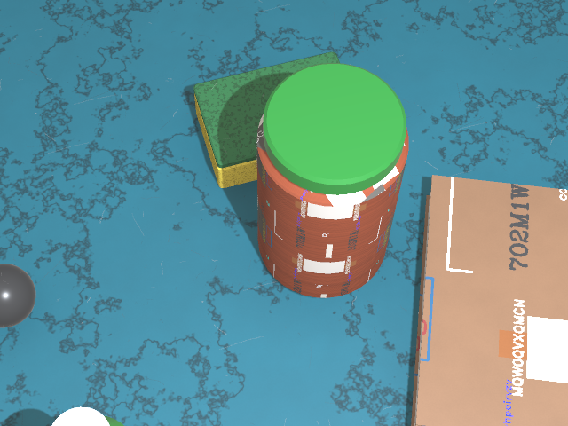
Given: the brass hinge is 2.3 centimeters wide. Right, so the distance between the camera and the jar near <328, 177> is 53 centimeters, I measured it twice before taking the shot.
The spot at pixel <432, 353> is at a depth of 60.9 centimeters.
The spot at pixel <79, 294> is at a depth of 65.1 centimeters.
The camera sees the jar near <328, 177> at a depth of 53 centimeters.
